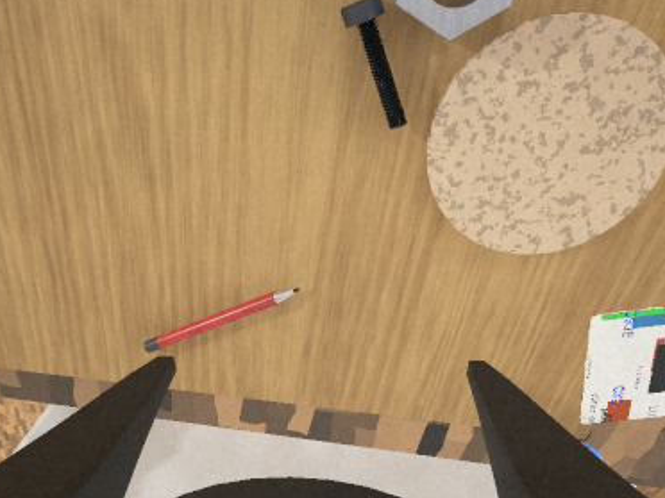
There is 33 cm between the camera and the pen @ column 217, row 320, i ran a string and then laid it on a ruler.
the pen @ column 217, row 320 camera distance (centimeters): 33
